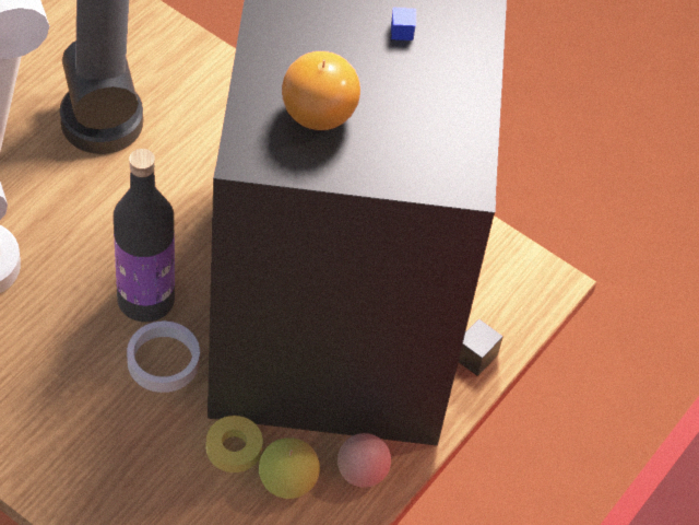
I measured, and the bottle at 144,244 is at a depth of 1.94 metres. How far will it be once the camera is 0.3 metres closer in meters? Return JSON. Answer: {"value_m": 1.64}
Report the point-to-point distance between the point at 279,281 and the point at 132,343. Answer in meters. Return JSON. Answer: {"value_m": 0.32}
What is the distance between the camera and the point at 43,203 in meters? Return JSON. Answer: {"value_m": 2.15}
